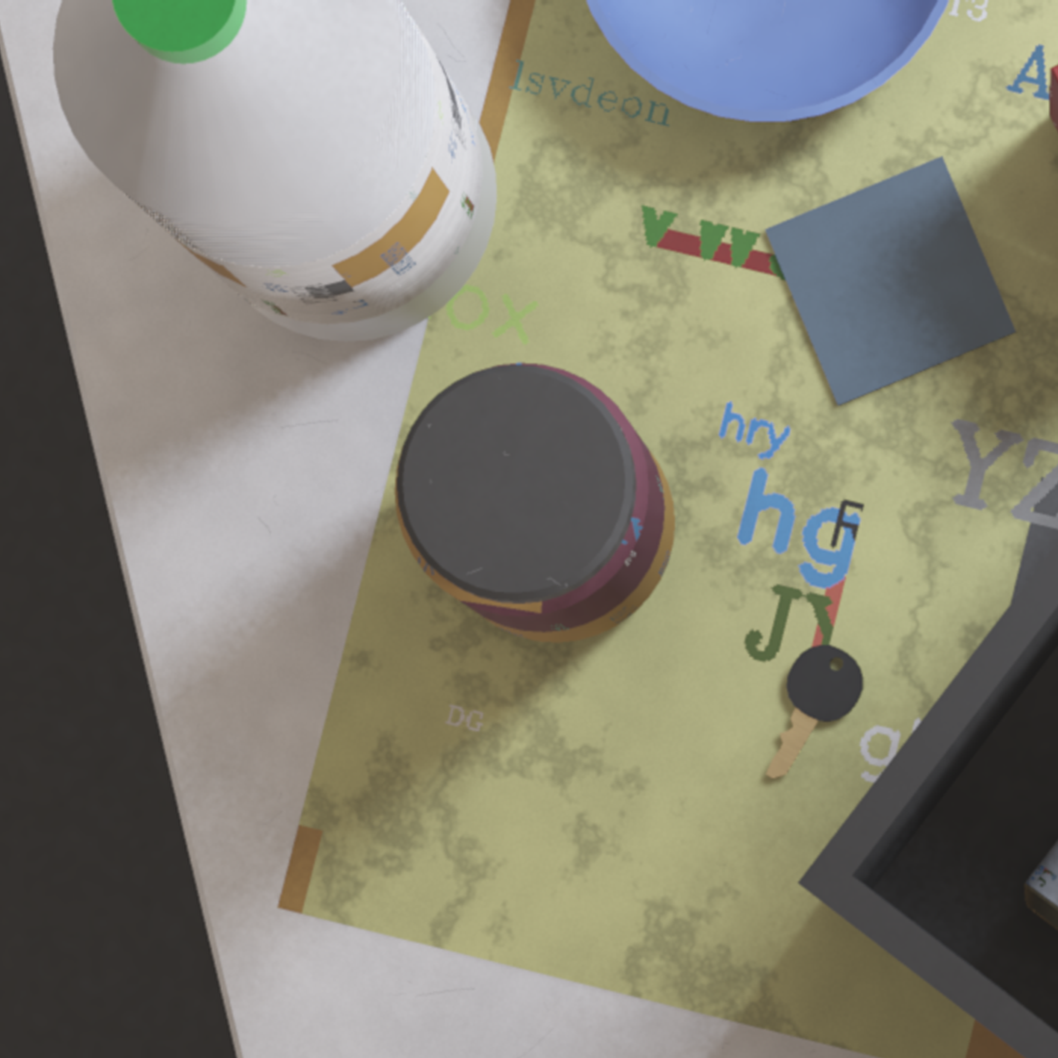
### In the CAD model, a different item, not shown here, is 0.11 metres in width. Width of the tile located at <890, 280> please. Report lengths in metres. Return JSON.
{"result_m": 0.06}

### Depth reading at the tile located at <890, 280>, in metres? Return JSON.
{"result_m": 1.51}

